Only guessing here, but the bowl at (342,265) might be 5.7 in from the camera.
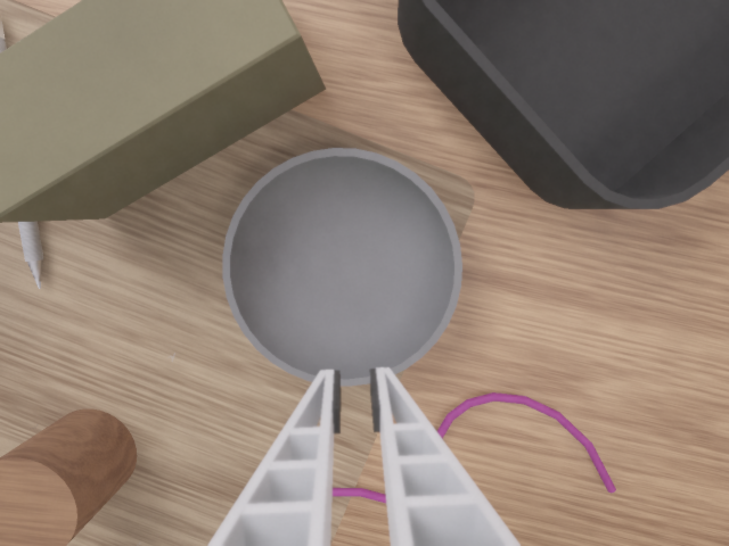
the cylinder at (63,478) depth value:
7 in.
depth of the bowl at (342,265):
7.9 in.
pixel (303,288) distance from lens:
8 in.
